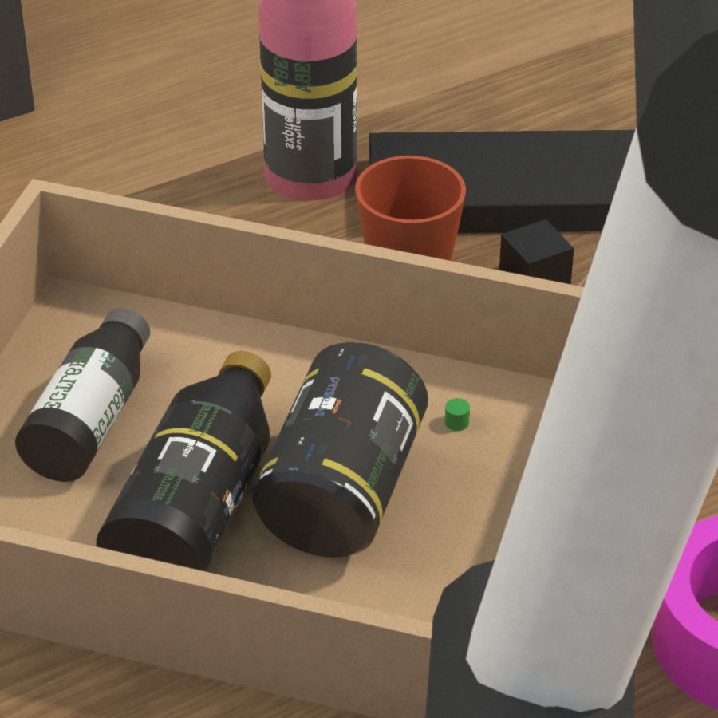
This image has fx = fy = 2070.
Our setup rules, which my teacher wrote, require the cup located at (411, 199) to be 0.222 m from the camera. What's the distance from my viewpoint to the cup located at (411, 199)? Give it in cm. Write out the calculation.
True size: about 7.2 cm
Endpoints: (355, 192), (460, 213)
Apparent size = sqrt((460 - 355)^2 + (213 - 192)^2) = 107 px
Distance from the camera = focal length * true size / apparent size = 2070 * 7.2 / 107 = 139.3 cm
